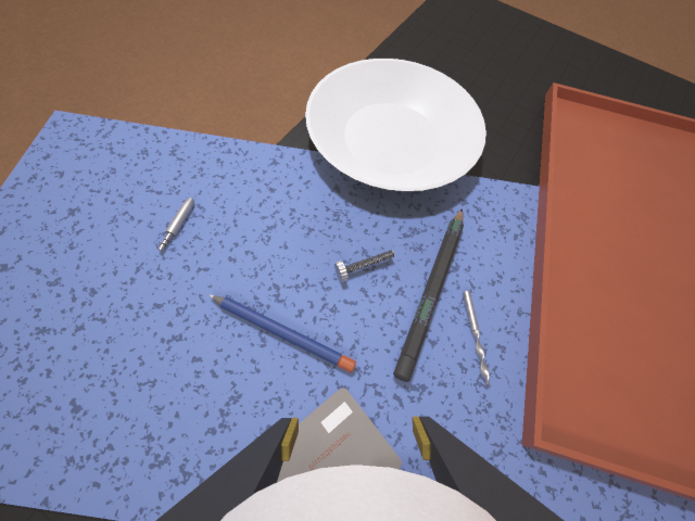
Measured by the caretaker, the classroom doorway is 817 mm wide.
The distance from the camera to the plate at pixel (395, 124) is 320 mm.
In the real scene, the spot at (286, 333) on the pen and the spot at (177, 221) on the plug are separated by 113 mm, point to point.
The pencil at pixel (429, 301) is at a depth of 242 mm.
